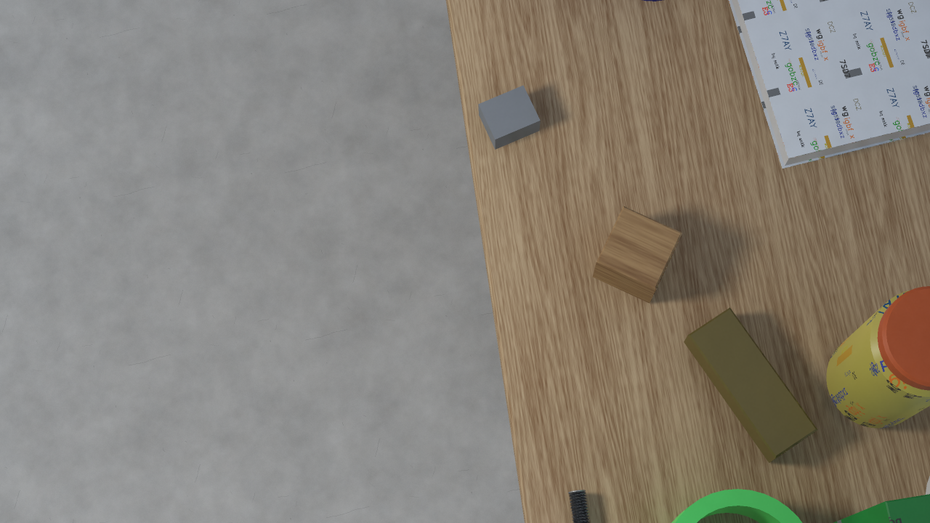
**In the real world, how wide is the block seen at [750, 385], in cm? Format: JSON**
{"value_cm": 3.8}

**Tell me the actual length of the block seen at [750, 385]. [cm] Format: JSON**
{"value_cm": 9.8}

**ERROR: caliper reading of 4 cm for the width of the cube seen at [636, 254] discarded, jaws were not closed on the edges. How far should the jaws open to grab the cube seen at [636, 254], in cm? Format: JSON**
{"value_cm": 4.2}

